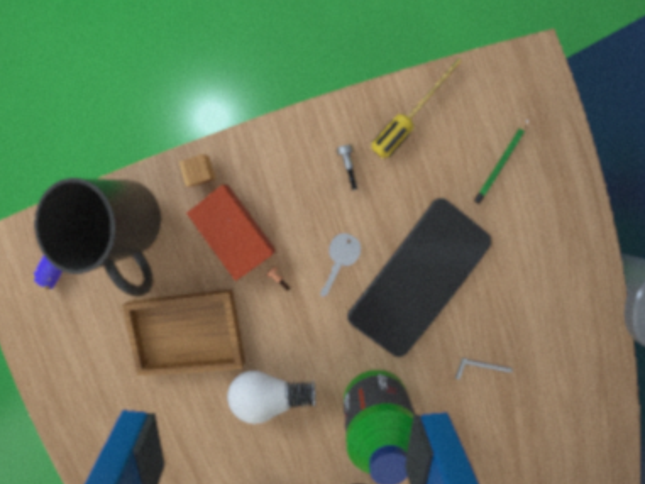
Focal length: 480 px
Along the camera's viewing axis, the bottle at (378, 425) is 34.9 centimetres out.
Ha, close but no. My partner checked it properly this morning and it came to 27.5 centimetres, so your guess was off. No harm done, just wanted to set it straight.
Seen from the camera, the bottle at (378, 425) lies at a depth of 27.5 centimetres.
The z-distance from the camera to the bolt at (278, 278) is 33.8 centimetres.
